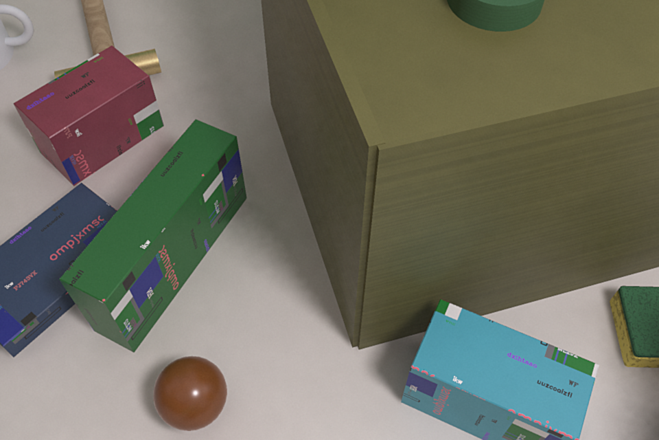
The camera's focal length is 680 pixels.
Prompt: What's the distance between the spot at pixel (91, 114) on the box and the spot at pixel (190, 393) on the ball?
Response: Approx. 29 cm

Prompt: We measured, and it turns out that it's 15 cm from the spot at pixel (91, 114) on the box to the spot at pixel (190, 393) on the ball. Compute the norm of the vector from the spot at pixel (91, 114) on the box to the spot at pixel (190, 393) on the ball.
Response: 15 cm

